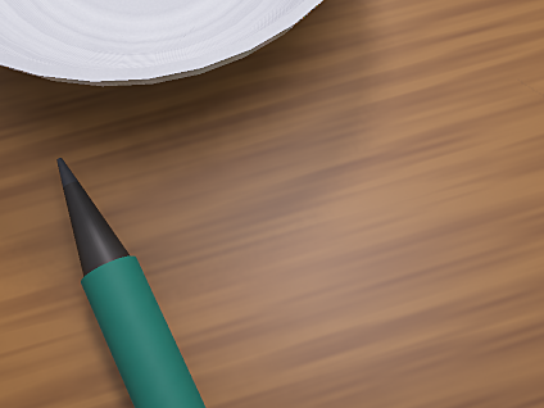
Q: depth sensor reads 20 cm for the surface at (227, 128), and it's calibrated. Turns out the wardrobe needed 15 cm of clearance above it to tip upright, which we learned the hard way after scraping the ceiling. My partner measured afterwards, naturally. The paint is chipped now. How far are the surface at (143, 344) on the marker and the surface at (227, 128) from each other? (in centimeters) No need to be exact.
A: 7 cm.
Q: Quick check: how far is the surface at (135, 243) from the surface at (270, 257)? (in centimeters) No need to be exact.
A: 4 cm.
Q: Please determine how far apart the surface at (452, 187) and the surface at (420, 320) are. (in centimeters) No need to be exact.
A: 4 cm.
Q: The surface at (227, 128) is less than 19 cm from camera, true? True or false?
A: False.
